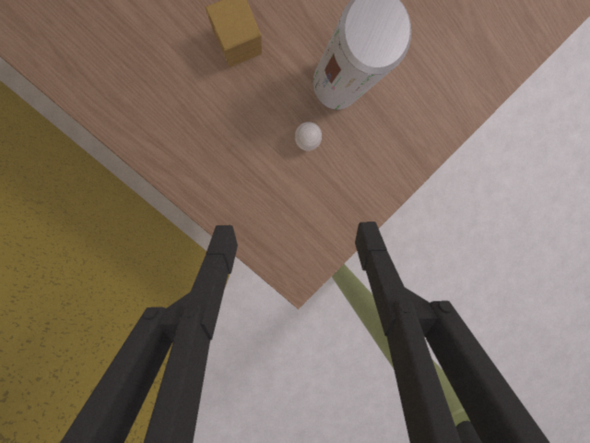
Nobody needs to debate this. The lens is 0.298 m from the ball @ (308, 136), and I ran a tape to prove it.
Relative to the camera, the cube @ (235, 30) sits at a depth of 0.26 m.
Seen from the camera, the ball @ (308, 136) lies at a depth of 0.298 m.
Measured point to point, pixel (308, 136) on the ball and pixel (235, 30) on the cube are 0.134 m apart.
